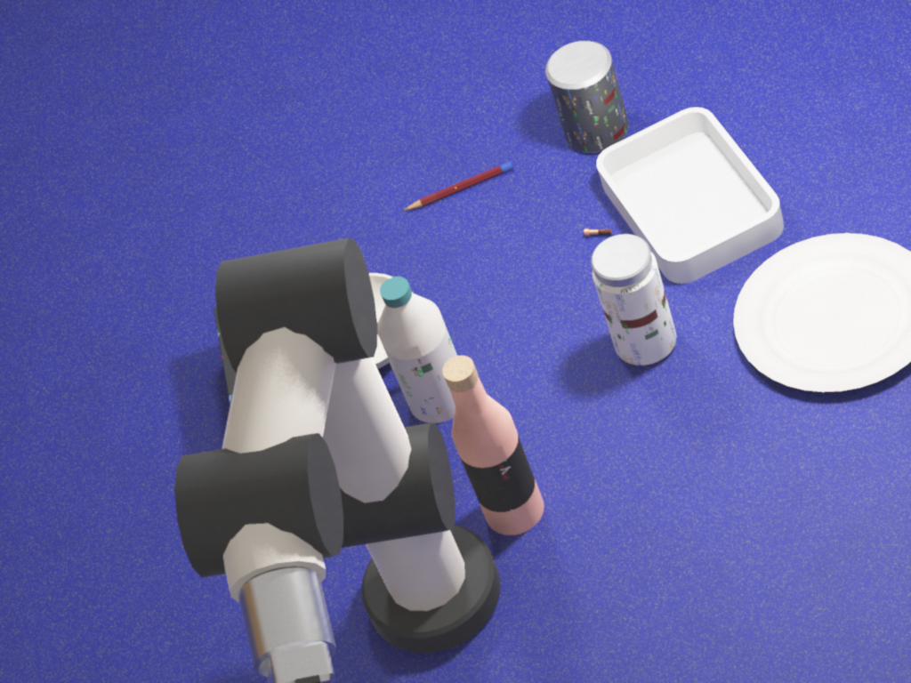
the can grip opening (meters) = 0.07
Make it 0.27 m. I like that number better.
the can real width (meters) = 0.07
